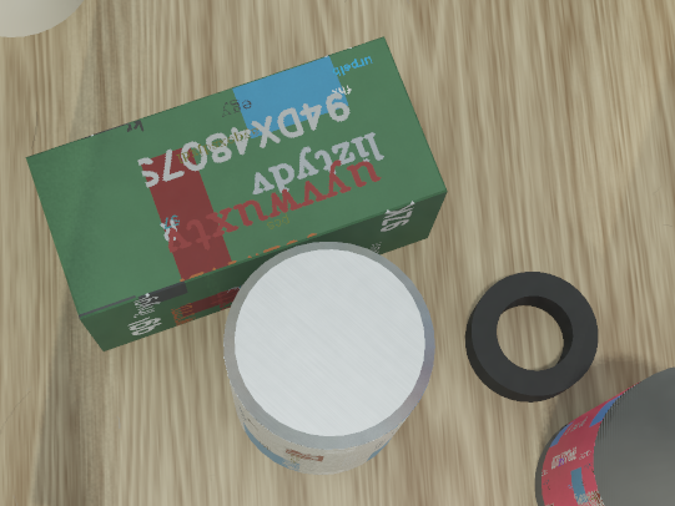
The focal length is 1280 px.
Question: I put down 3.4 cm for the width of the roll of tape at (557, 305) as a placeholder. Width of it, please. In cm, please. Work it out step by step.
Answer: Depth: about 54.1 cm
Endpoints: (484, 384), (577, 290)
Apparent size = sqrt((577 - 484)^2 + (384 - 290)^2) = 132 px
True size = depth * apparent size / focal length = 54.1 * 132 / 1280 = 5.6 cm
